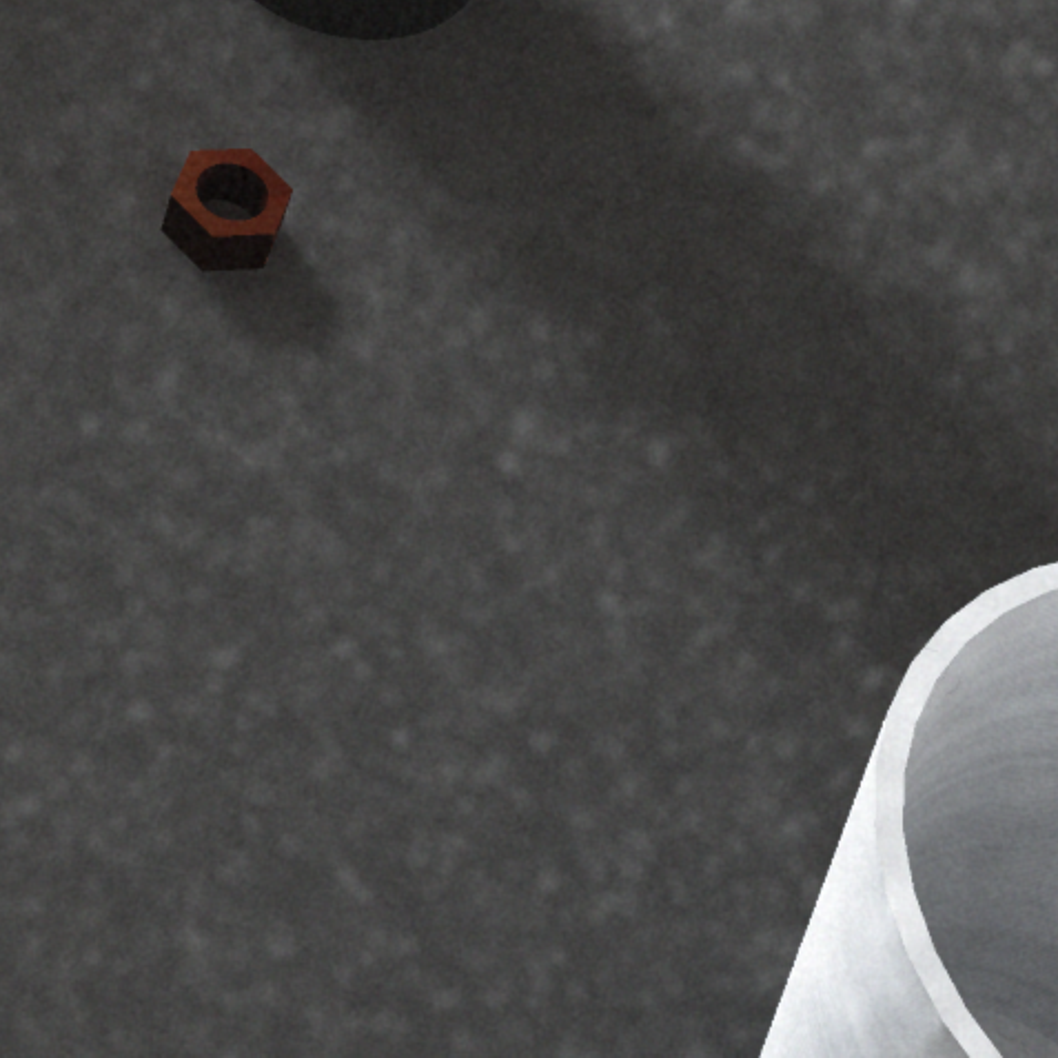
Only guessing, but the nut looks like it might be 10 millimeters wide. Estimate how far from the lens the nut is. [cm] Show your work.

Actual span ~ 1.6 cm
Edge pixels: (173, 188), (278, 230)
Span in the image = sqrt((278 - 173)**2 + (230 - 188)**2) = 113 px
Focal length ~ 3210 px
Depth = focal length * actual span / span in the image = 3210 * 1.6 / 113 = 45.5 cm
